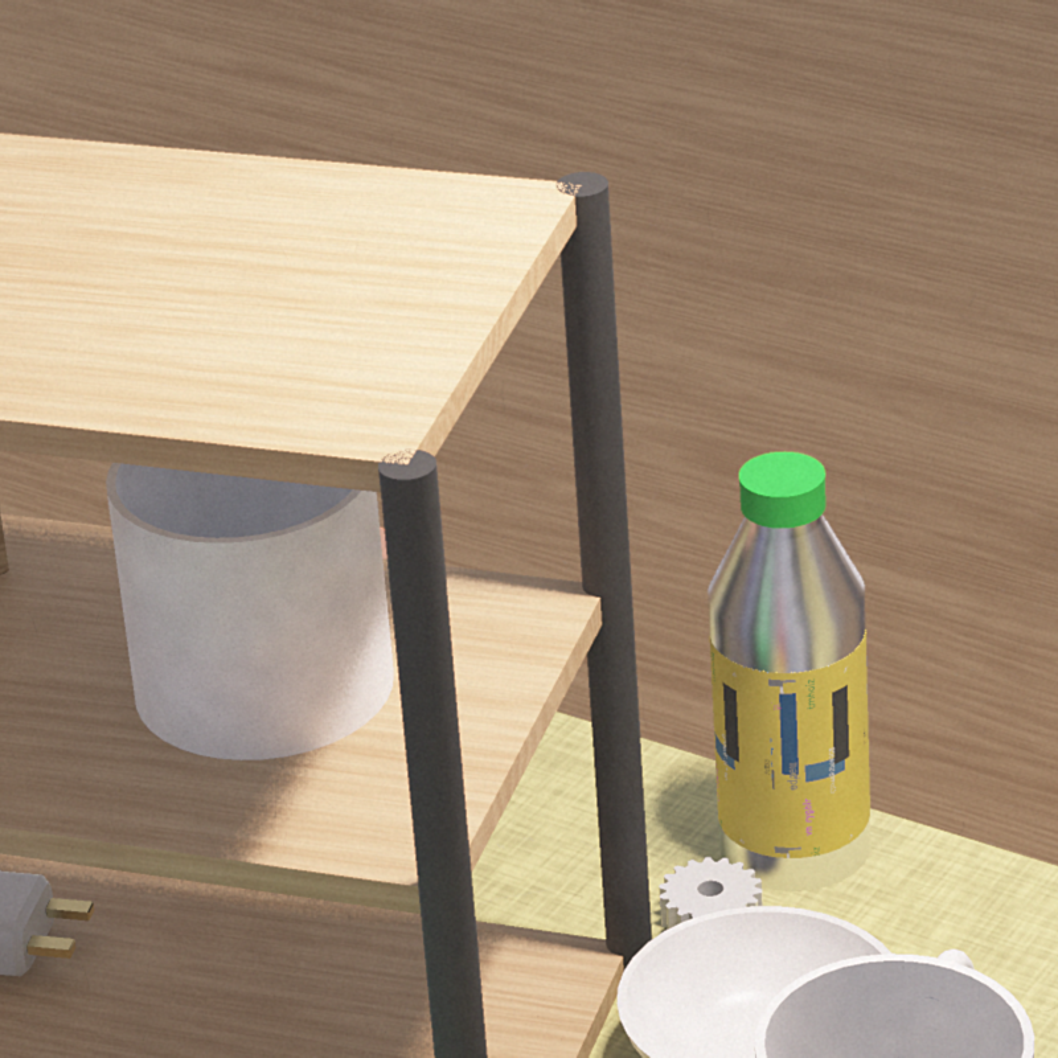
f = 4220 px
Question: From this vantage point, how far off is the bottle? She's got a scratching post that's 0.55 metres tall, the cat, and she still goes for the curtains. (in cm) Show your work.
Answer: Actual span ≈ 5.4 cm
Endpoints: (712, 674), (865, 669)
Span in the image = √((865 − 712)² + (674 − 669)²) = 153 px
Distance from the camera = focal length × actual span / span in the image = 4220 × 5.4 / 153 = 148.9 cm
